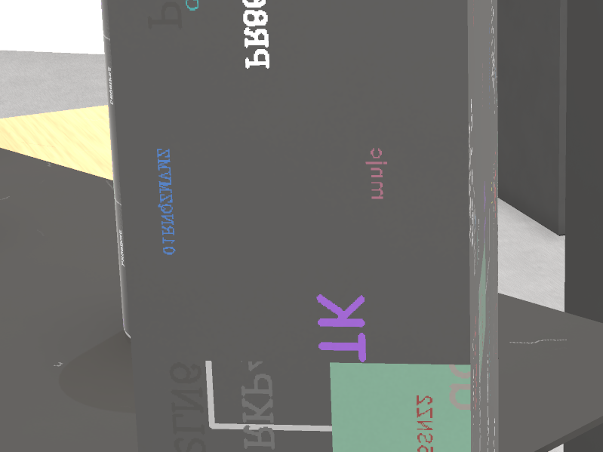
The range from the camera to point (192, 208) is 32.8 centimeters.
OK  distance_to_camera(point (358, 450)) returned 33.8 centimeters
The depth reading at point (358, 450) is 33.8 centimeters.
